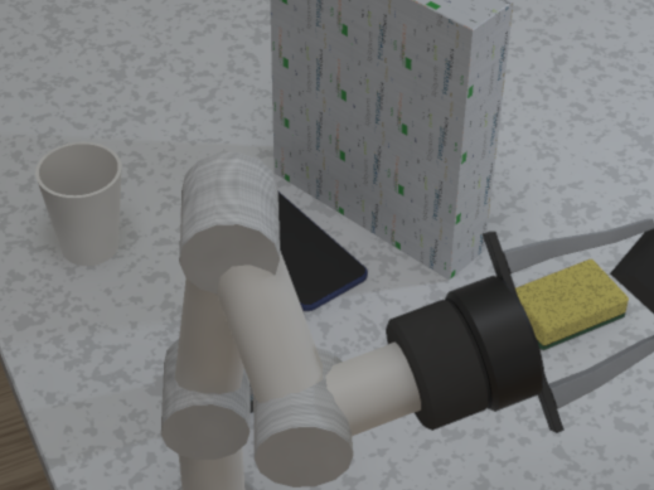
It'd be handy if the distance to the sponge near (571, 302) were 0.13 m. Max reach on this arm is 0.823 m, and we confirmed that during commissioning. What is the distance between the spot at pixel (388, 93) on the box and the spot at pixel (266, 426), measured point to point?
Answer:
Around 0.446 m
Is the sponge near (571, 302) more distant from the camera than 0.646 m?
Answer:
Yes
